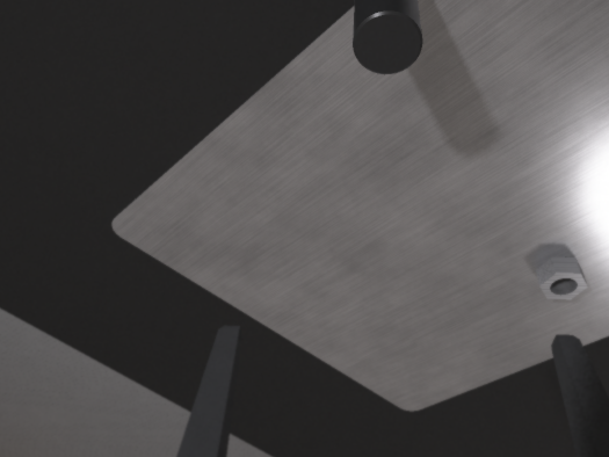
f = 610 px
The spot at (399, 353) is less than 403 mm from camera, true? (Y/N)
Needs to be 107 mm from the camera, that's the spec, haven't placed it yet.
N

